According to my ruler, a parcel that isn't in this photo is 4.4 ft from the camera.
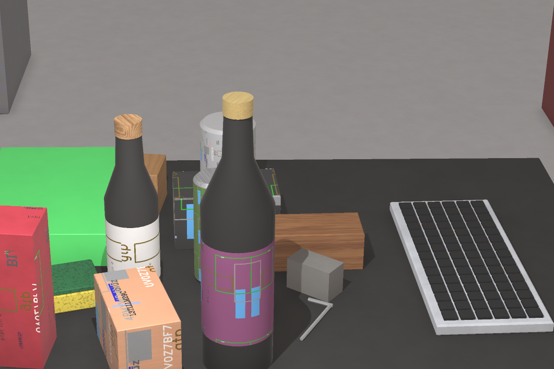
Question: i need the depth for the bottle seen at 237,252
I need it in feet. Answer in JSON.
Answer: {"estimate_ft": 4}

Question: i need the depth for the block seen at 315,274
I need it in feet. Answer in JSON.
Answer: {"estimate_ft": 4.6}

